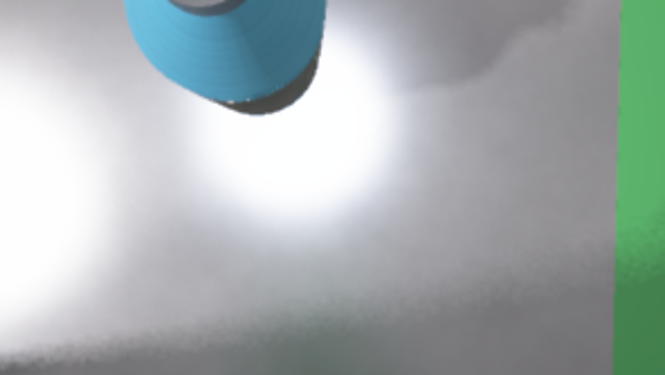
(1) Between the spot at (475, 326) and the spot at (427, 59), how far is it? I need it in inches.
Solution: 6
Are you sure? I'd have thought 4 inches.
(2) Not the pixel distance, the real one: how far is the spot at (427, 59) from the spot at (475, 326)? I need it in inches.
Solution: 6
